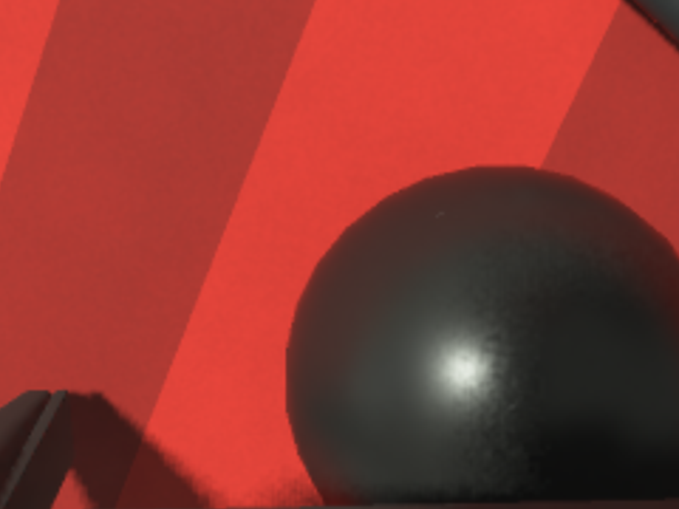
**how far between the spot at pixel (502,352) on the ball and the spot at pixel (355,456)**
Roughly 1.6 centimetres

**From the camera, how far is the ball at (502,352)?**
Roughly 7.7 centimetres

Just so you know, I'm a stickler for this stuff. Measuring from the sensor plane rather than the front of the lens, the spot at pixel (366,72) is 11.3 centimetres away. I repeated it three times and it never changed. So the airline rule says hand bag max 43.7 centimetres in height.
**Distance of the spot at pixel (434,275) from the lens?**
Roughly 8.3 centimetres

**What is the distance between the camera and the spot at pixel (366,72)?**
11.3 centimetres

